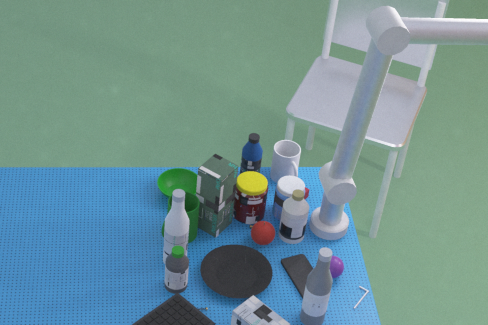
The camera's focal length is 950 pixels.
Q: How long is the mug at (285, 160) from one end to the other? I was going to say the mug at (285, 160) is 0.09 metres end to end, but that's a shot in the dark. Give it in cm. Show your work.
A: Distance from the camera ≈ 265.5 cm
Edge pixels: (283, 176), (288, 140)
Size in pixels = √((288 − 283)² + (176 − 140)²) = 36 px
True size = distance from the camera × size in pixels / focal length = 265.5 × 36 / 950 = 10.1 cm
